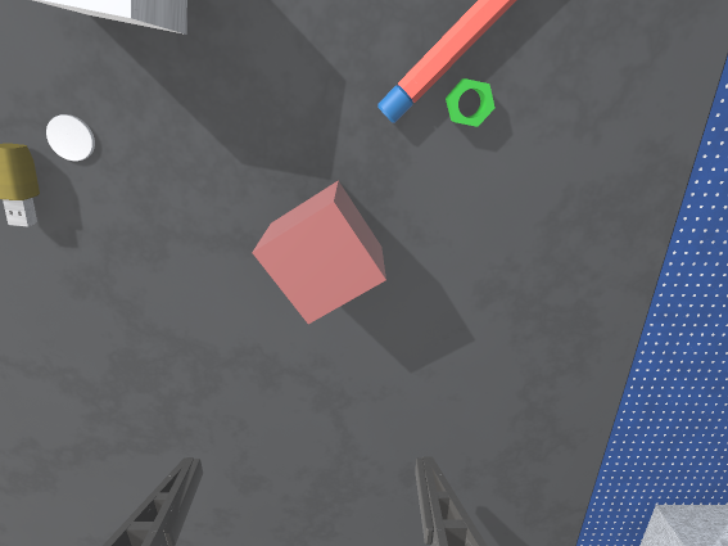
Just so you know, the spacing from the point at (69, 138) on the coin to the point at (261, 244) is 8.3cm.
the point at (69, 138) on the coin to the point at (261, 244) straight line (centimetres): 8.3
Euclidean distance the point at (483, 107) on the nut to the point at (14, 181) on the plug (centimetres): 16.7
